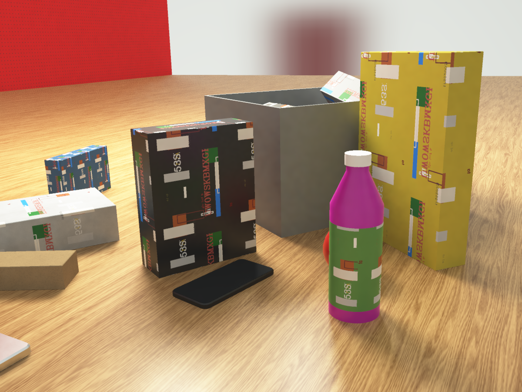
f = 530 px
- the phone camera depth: 719 mm.
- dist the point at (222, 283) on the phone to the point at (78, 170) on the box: 565 mm.
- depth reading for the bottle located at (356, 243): 598 mm.
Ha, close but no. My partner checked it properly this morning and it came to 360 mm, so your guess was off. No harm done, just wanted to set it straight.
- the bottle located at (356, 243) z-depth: 360 mm.
